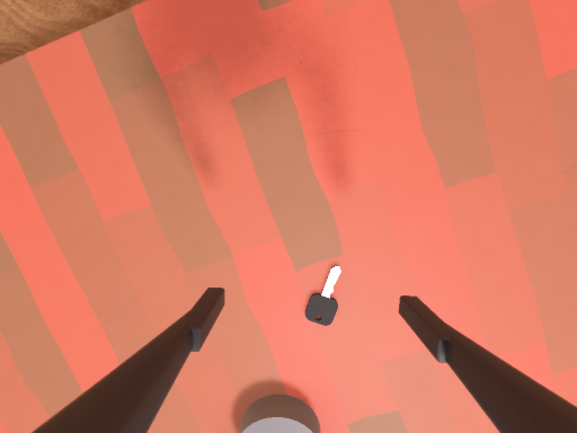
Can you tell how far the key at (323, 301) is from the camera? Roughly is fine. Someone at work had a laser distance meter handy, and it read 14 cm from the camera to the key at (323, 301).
14 cm.
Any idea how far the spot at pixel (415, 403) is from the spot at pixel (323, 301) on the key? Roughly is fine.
8 cm.
